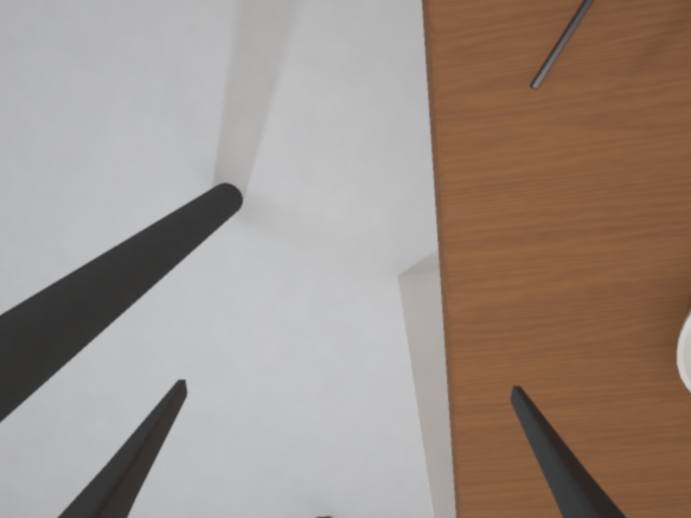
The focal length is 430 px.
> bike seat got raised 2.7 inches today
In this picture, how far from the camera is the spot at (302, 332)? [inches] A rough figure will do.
53 inches
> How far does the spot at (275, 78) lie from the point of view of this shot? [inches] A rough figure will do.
43 inches
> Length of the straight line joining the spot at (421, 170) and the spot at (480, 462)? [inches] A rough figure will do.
37 inches
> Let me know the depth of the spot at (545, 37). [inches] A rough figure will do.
8 inches
